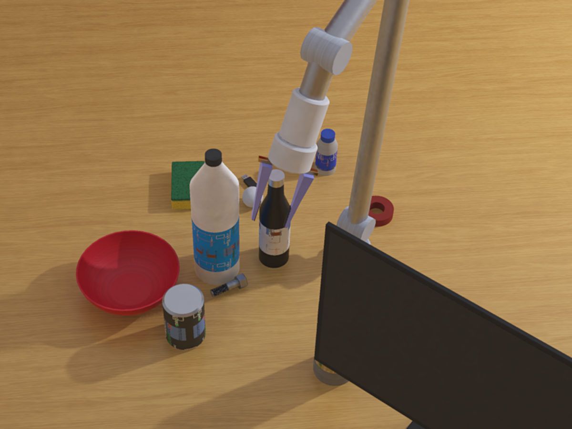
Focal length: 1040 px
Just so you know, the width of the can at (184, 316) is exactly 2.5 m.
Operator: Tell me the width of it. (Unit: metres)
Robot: That 2.5 m doesn't fit this picture. I'd estimate 0.07 m.
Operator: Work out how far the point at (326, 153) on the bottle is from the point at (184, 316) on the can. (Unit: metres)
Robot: 0.52 m.
